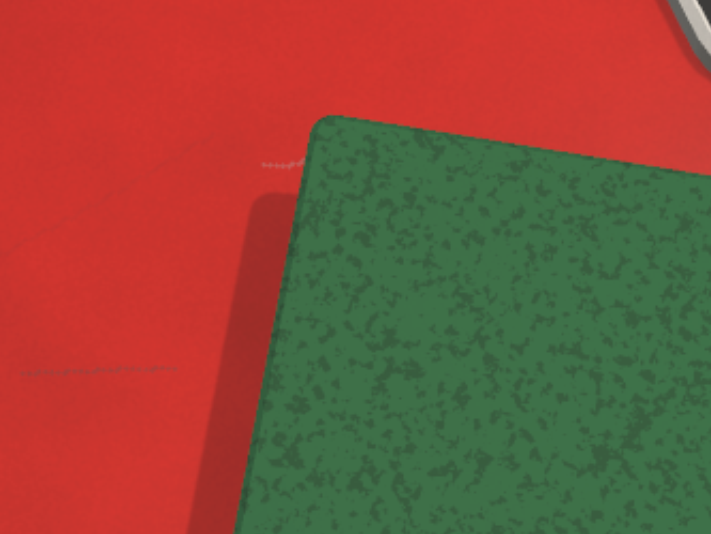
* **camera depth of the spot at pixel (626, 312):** 38.7cm.
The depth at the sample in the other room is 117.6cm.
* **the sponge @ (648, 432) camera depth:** 38.2cm.
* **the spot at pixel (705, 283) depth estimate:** 38.9cm.
